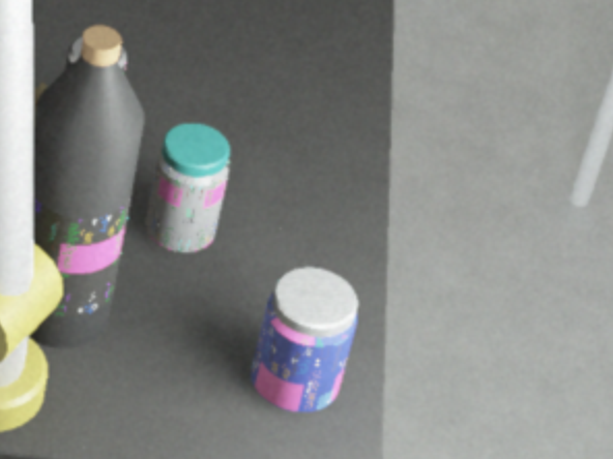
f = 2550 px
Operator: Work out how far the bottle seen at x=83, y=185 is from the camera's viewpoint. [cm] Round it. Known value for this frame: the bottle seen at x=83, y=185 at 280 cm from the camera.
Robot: 280 cm
